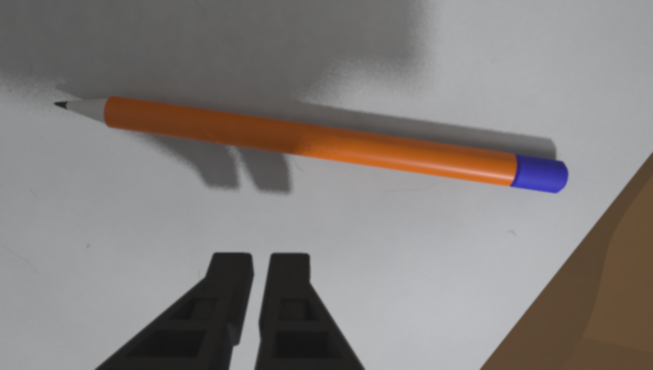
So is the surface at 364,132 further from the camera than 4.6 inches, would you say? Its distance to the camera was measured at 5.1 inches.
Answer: yes
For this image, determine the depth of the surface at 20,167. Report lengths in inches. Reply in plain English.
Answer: That's 5.8 inches.
